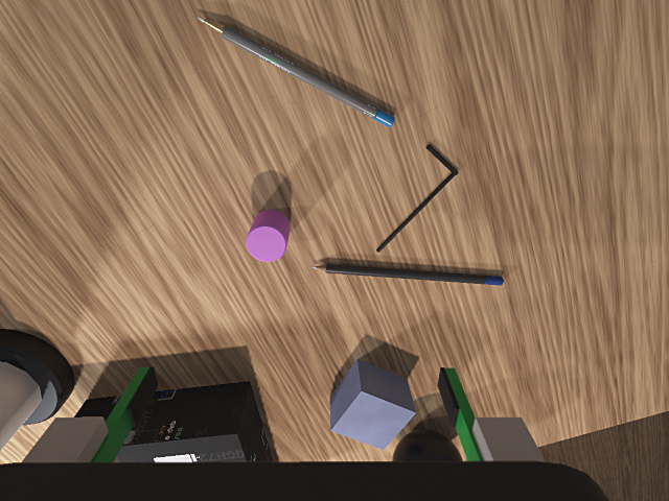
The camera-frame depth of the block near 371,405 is 30.8 cm.
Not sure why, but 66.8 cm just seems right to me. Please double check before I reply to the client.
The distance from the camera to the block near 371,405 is 30.8 cm.
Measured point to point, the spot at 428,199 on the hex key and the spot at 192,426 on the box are 25 cm apart.
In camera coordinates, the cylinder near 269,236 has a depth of 24.9 cm.
